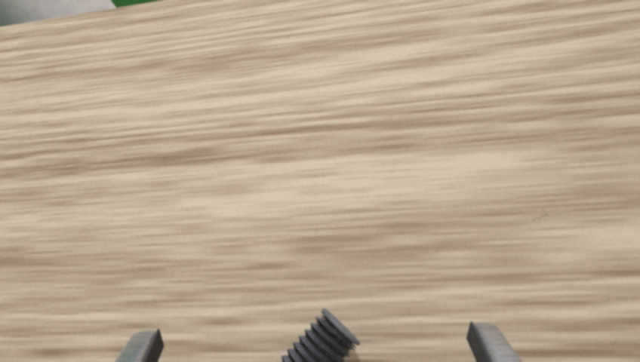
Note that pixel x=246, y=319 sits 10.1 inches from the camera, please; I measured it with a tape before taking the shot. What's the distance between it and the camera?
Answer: 10.1 inches
